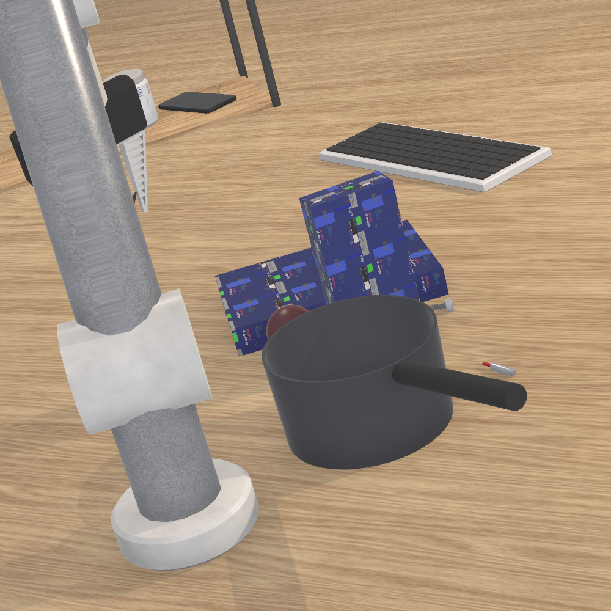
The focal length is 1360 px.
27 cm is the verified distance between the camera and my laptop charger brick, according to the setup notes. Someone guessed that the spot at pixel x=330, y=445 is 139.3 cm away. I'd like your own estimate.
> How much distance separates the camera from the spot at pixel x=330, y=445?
The spot at pixel x=330, y=445 sits about 124.6 cm away.
